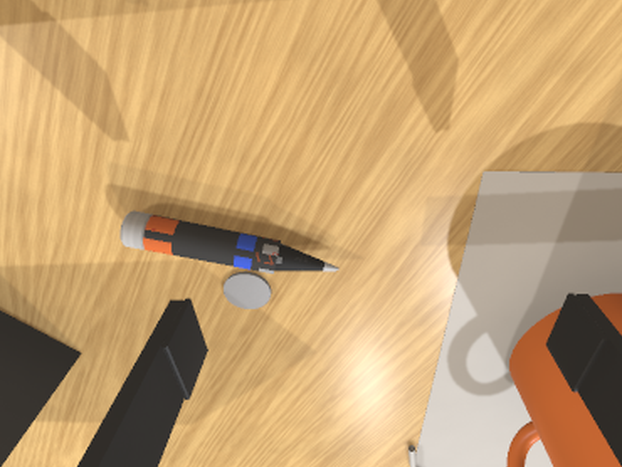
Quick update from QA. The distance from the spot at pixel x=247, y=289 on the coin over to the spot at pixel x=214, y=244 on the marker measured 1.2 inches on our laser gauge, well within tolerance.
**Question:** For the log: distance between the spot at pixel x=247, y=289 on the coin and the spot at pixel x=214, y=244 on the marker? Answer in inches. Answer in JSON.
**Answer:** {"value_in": 1.2}

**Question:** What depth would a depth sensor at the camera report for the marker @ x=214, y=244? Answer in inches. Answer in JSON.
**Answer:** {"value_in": 5.2}

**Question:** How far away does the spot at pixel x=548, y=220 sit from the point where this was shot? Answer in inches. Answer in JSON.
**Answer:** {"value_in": 5.1}

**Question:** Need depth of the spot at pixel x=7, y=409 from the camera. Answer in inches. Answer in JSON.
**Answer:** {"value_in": 5.9}

